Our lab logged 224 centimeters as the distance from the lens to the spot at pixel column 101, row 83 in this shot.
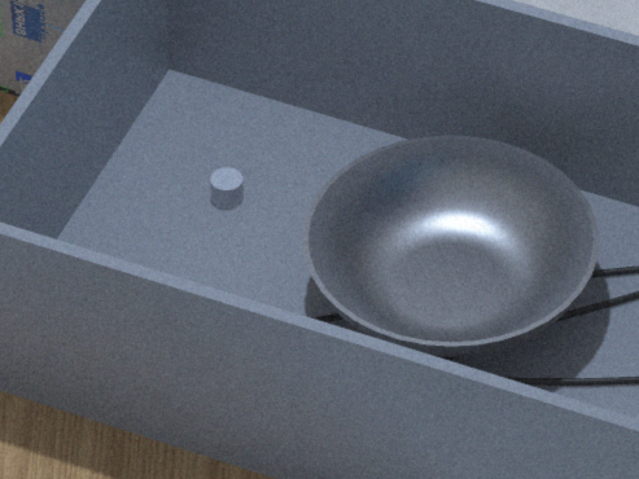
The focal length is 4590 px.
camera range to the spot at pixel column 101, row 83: 224 centimeters
